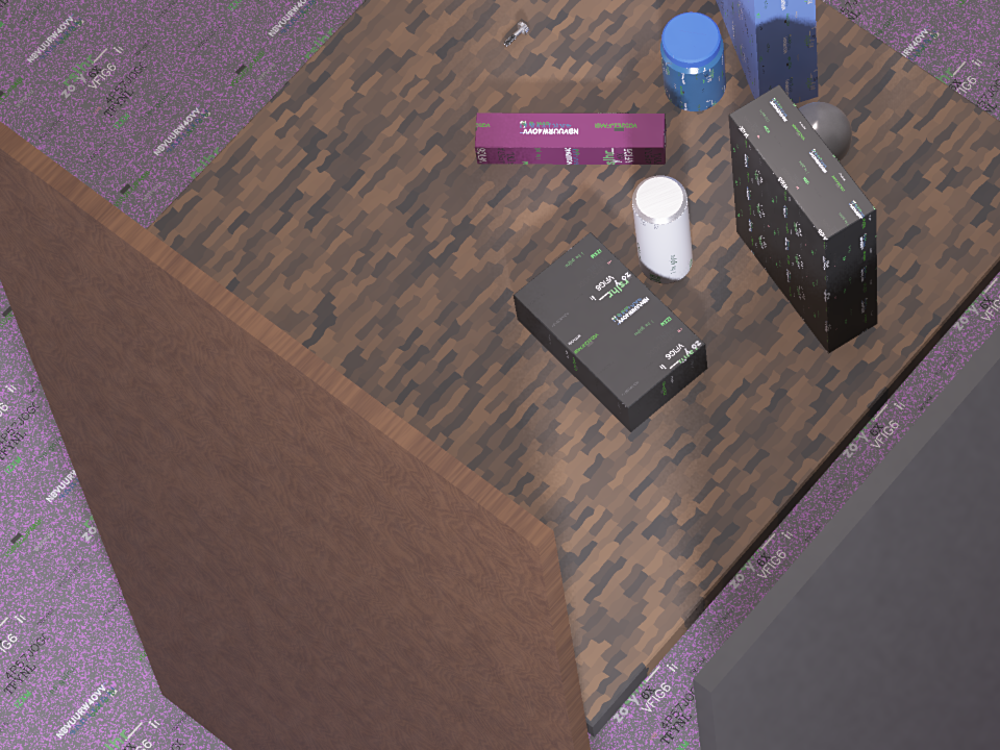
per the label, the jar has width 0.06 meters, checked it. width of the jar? 0.06 meters.
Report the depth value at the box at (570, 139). 4.42 meters.
